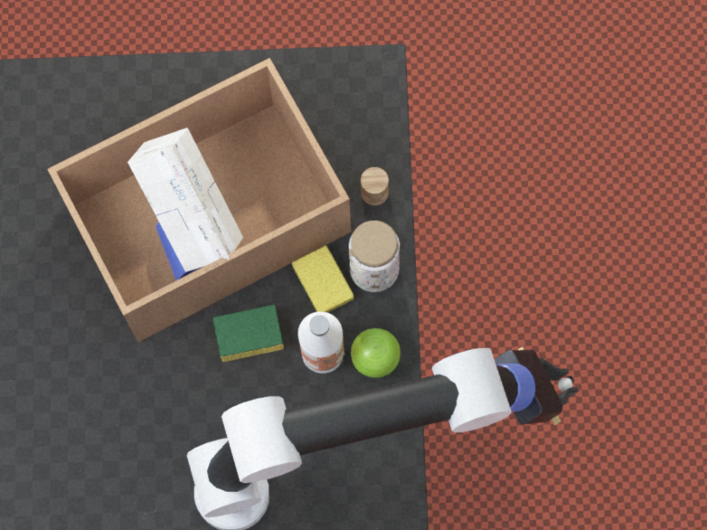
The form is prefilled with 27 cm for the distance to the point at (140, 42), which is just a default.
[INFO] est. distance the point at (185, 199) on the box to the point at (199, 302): 21 cm
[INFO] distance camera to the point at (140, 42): 400 cm
